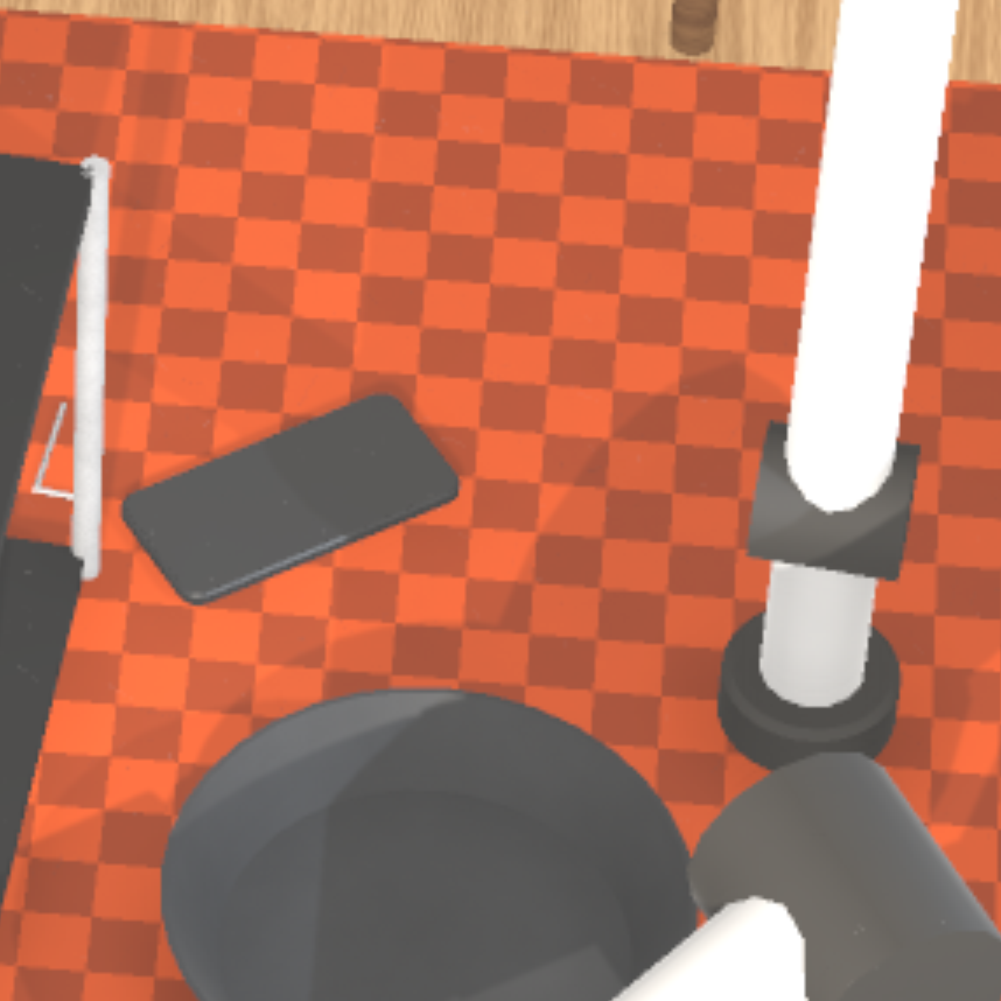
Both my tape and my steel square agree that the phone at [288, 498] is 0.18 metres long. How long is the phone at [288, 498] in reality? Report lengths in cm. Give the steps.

True span ≈ 18.0 cm (your figure)
No estimate is needed, so the answer is 18.0 cm.
